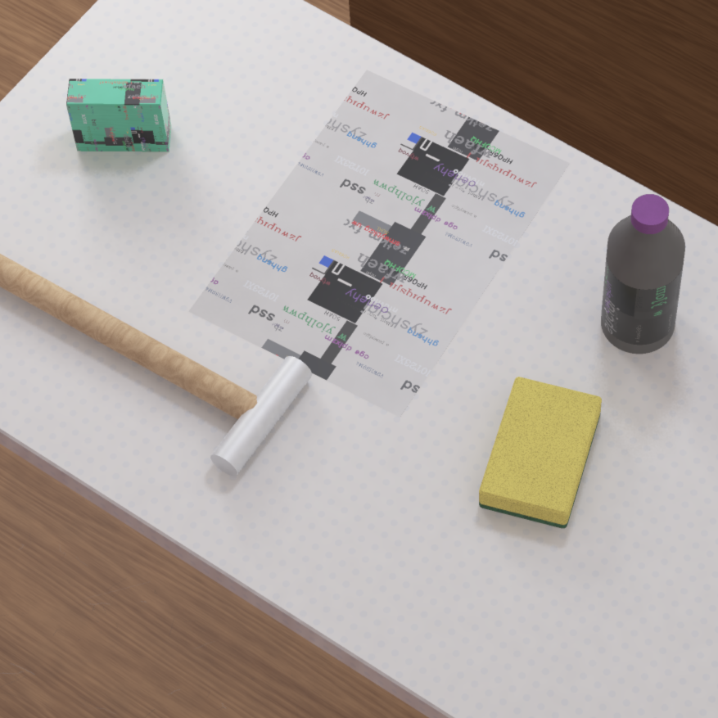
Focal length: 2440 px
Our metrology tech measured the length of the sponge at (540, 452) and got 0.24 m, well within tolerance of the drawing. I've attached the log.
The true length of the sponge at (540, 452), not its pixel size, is 0.24 m.
